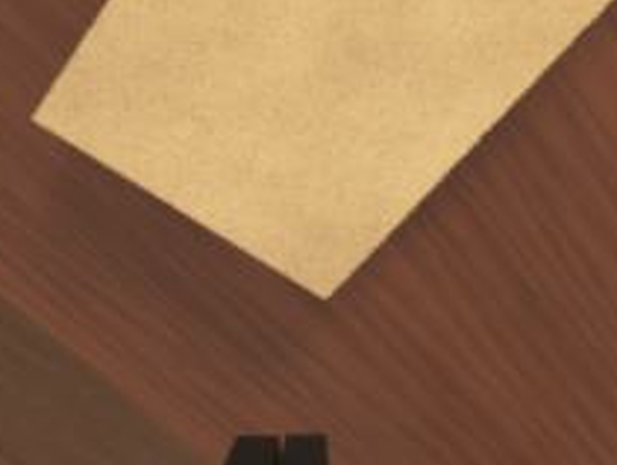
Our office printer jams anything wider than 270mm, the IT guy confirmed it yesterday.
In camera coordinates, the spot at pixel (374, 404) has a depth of 453mm.
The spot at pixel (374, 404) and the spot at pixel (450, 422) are 43mm apart.
